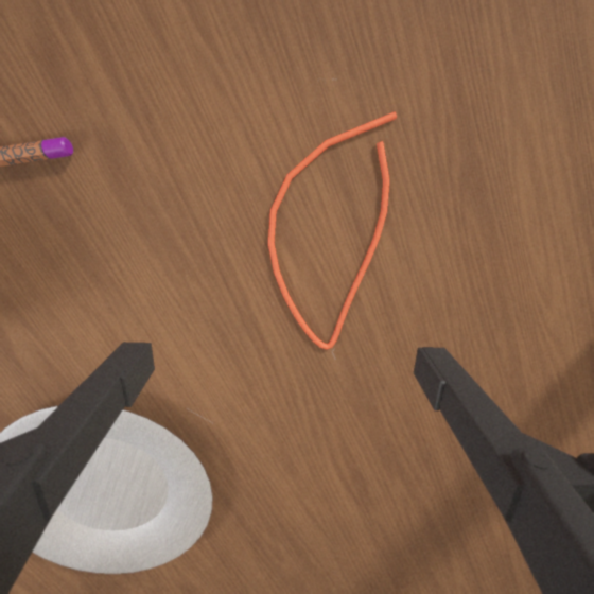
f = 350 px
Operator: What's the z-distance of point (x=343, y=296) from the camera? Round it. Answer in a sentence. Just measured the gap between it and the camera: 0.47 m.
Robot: The camera is separated from point (x=343, y=296) by 0.47 m.
